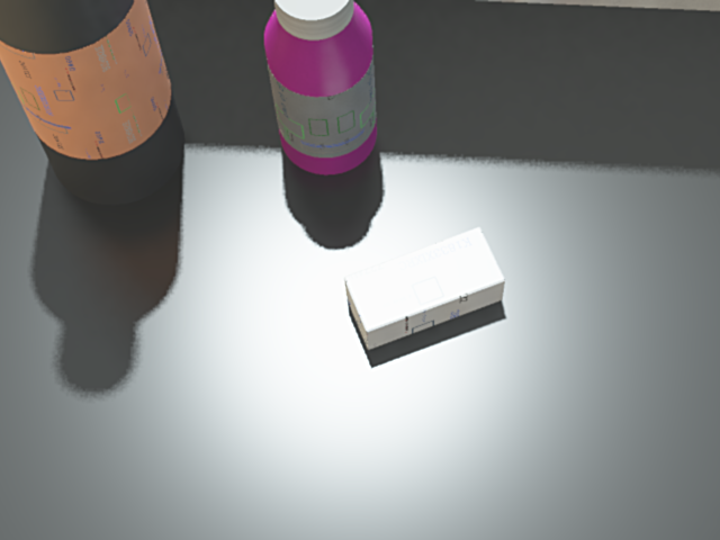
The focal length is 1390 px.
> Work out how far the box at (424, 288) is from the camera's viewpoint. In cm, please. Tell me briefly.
About 56.3 cm from the camera.
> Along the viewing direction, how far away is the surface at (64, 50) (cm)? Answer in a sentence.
I'd say 50.2 cm.
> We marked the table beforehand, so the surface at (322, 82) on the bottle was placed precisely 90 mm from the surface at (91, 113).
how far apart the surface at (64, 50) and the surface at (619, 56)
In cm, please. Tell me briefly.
Straight line: 25.9 cm.
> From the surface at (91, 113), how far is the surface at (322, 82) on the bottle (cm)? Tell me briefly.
9 cm
